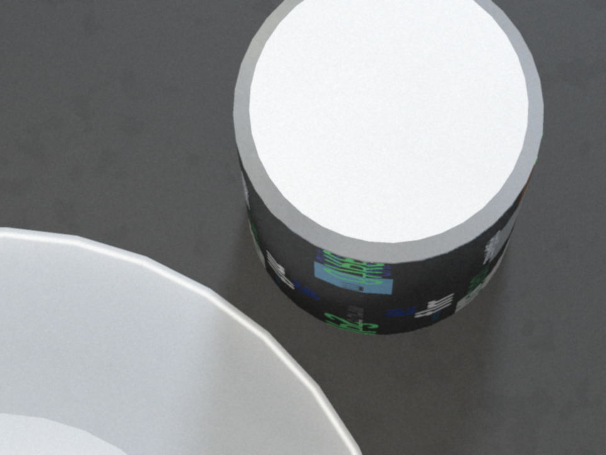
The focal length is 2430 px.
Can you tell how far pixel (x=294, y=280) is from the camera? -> around 63.7 centimetres
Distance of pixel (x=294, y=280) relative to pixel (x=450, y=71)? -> around 8.7 centimetres
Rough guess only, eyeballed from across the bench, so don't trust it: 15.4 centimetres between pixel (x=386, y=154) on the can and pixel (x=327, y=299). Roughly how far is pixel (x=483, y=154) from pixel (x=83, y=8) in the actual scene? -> around 16.9 centimetres
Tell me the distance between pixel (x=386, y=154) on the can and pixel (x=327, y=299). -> around 7.3 centimetres
